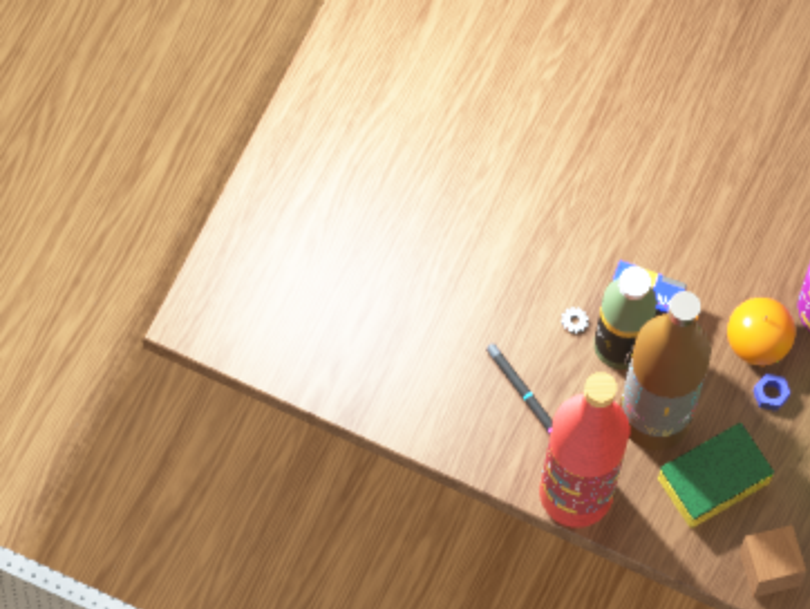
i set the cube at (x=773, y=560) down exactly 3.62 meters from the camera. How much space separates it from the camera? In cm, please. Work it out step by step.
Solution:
Depth ≈ 362.0 cm (from the question)
Answer: 362.0 cm
